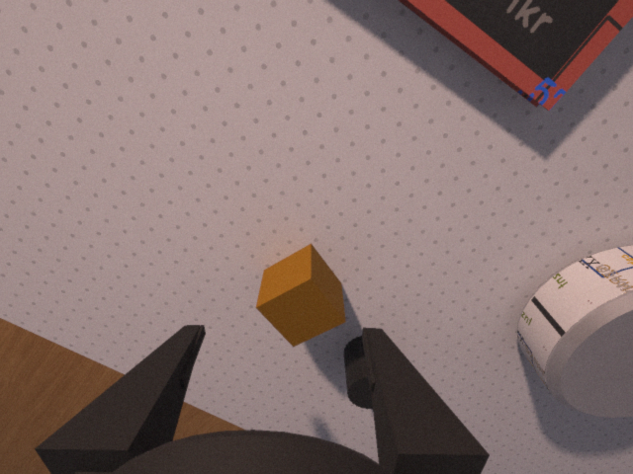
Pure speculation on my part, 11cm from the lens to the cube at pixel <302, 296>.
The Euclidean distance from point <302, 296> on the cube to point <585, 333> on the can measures 11.8cm.
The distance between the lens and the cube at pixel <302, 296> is 14.3cm.
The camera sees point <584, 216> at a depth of 15.7cm.
